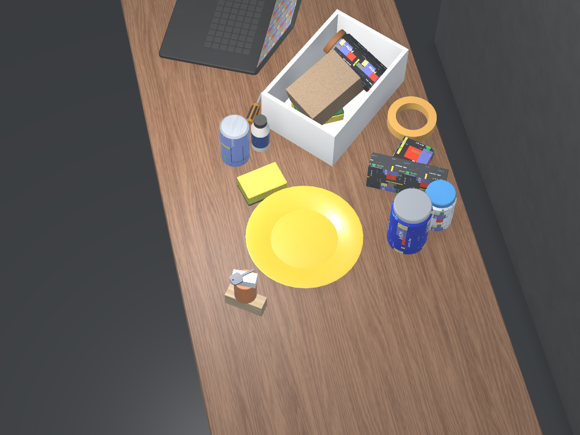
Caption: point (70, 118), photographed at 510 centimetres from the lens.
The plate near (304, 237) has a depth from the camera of 376 centimetres.
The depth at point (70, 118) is 510 centimetres.
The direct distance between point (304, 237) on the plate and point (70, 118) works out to 168 centimetres.
